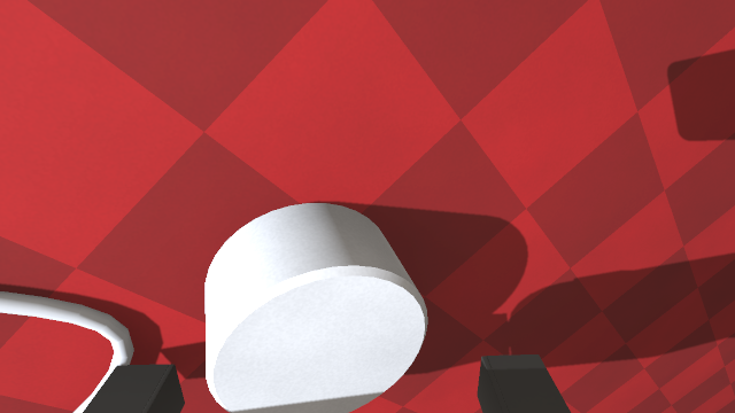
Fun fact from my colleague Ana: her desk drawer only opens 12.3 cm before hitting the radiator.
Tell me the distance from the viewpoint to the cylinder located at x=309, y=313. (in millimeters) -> Somewhere near 86mm.
